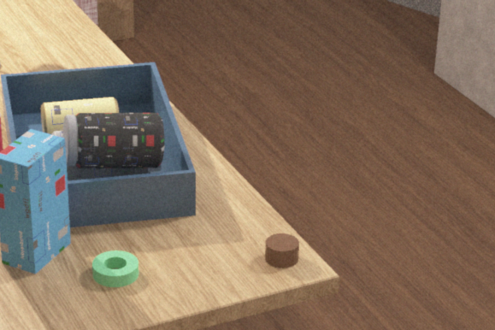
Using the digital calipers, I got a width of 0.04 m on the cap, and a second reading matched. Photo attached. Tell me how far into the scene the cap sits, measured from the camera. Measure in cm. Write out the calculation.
Actual size = 4.0 cm (from the question)
Endpoints: (265, 250), (298, 250)
Apparent size = 298 − 265 = 33 px
Focal length ≈ 1440 px
Depth = focal length × actual size ÷ apparent size = 1440 × 4.0 ÷ 33 = 174.5 cm
